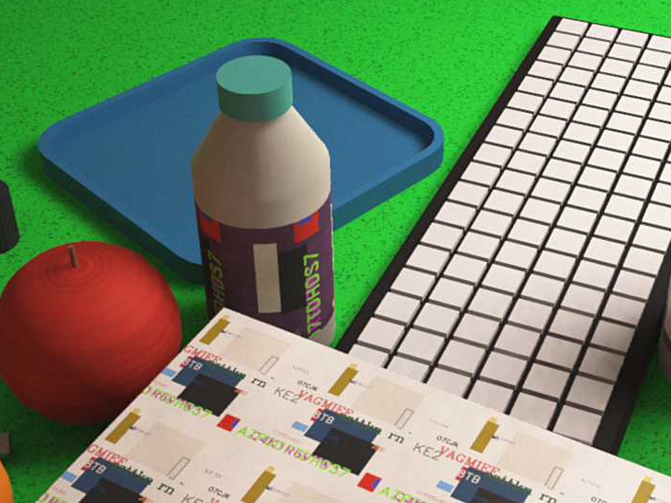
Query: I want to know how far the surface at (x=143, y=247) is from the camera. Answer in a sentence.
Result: It's roughly 24.8 inches from the lens.
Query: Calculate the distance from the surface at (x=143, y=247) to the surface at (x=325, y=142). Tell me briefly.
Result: 5 inches or so.
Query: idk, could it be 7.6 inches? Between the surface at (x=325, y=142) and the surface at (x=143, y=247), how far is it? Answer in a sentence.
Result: I'd say 5 inches.
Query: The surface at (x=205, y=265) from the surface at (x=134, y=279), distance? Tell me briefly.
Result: Straight line: 1.6 inches.
